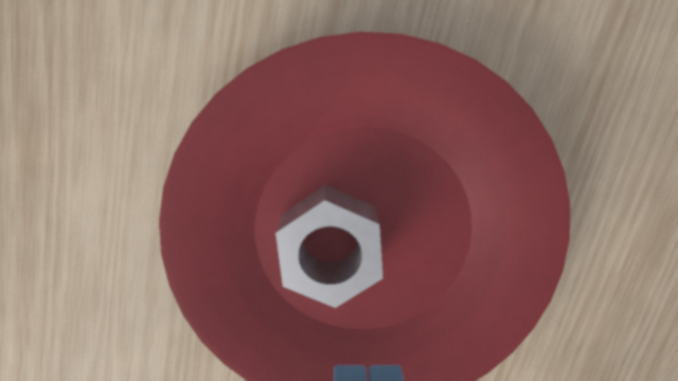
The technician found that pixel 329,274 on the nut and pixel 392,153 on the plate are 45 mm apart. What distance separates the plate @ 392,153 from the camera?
Approximately 157 mm
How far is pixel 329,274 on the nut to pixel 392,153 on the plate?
45 mm
